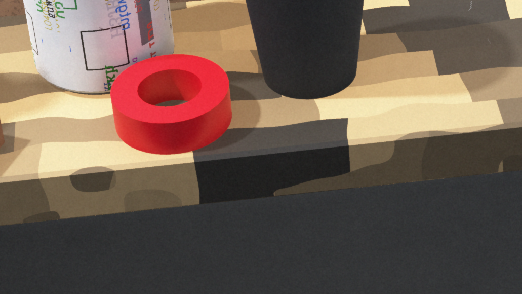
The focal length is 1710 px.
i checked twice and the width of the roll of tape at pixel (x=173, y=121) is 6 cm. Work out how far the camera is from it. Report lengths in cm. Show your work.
Physical size ≈ 6.0 cm, as given
Edge pixels: (112, 110), (229, 98)
Size in pixels = √((229 − 112)² + (110 − 98)²) = 118 px
Depth = focal length × physical size ÷ size in pixels = 1710 × 6.0 ÷ 118 = 86.9 cm
